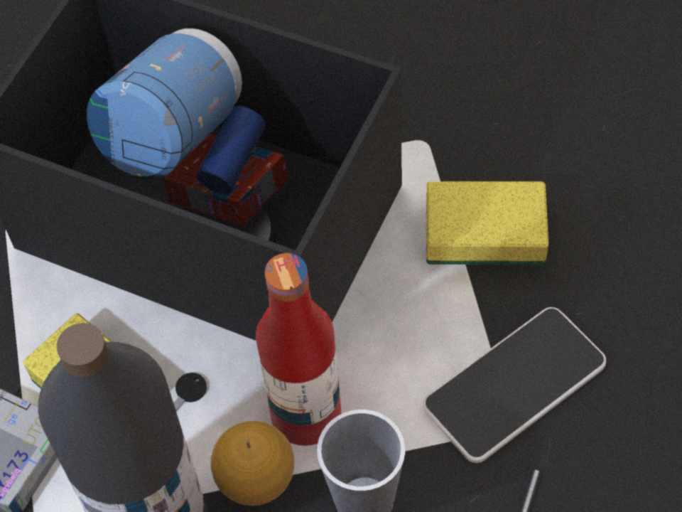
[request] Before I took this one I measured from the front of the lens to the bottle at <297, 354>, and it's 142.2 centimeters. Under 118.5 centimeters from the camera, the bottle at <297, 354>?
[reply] no
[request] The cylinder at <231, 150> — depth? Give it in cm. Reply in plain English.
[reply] The camera sees the cylinder at <231, 150> at a depth of 162.6 centimeters.
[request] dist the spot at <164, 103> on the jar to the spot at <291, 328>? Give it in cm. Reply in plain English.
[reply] The straight-line distance between the spot at <164, 103> on the jar and the spot at <291, 328> is 29.9 centimeters.
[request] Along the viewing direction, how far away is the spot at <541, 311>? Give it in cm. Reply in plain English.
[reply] Seen from the camera, the spot at <541, 311> lies at a depth of 167 centimeters.
